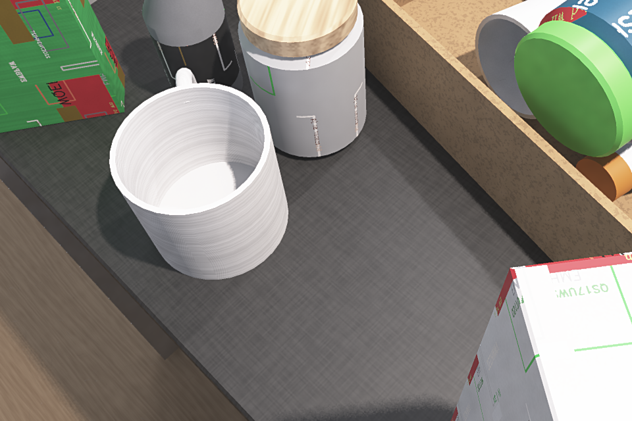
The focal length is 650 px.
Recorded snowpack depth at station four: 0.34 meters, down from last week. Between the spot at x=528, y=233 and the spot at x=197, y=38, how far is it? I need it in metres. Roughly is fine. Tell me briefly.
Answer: Roughly 0.23 meters.
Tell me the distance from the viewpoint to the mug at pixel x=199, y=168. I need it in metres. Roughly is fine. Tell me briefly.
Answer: Maybe 0.43 meters.
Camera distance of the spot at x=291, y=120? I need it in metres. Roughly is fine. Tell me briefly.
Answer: 0.39 meters from the camera.
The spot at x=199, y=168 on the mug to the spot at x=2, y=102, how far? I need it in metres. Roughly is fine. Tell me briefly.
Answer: Approximately 0.14 meters.
